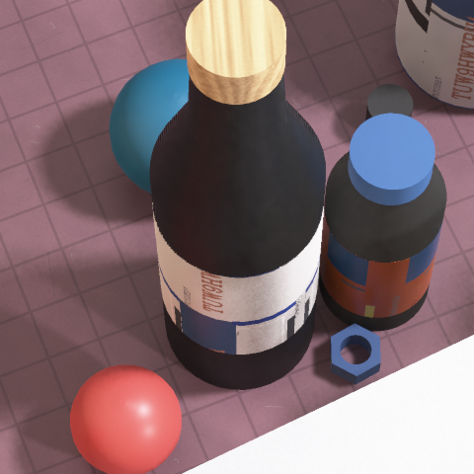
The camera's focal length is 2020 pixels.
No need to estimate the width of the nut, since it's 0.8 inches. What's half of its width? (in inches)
0.4 inches

